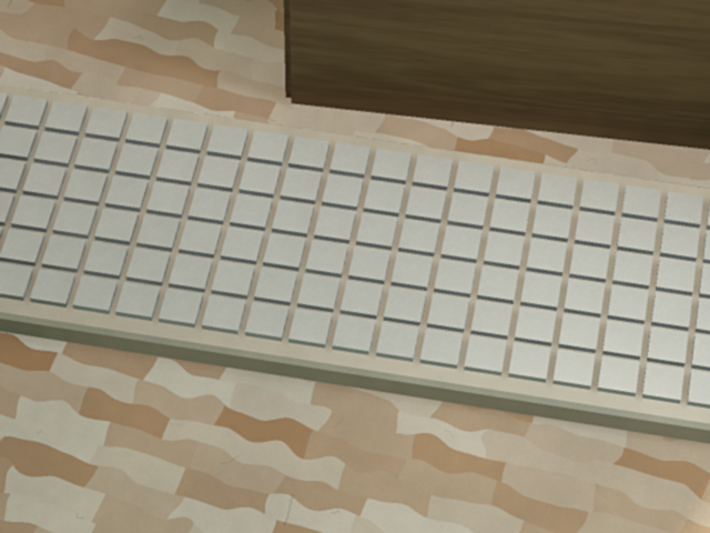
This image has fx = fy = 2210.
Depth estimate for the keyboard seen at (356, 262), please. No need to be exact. about 97 centimetres
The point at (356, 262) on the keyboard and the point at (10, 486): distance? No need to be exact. about 18 centimetres
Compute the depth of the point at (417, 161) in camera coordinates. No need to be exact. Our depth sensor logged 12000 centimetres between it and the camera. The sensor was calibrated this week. I think there's been a mix-up: it looks like 100 centimetres, not 12000 centimetres.
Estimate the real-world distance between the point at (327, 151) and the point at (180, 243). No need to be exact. about 8 centimetres
